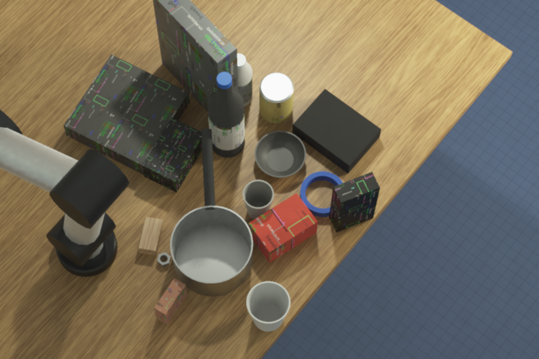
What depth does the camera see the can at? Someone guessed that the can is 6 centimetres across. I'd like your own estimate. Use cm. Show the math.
Physical span ≈ 7.1 cm
Endpoints: (259, 97), (292, 97)
Span in pixels = 292 - 259 = 33 px
Focal length ≈ 1270 px
Distance = focal length · physical span / span in pixels = 1270 · 7.1 / 33 = 273.2 cm
